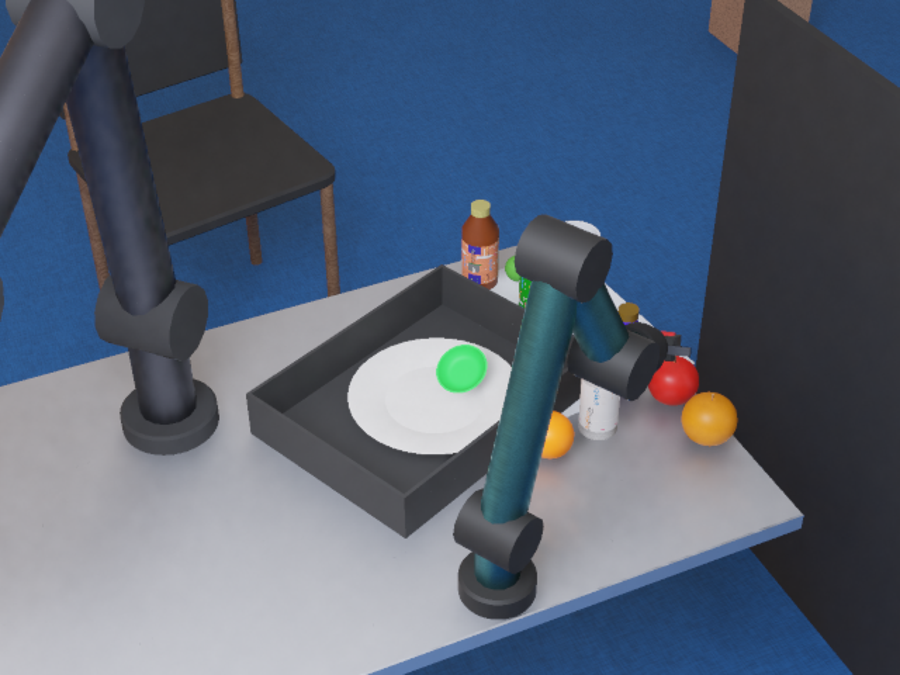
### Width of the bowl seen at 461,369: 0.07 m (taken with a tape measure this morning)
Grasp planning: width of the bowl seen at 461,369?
0.07 m.

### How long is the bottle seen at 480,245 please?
0.13 m.

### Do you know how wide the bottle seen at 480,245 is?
0.05 m.

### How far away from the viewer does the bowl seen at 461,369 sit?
1.94 m.

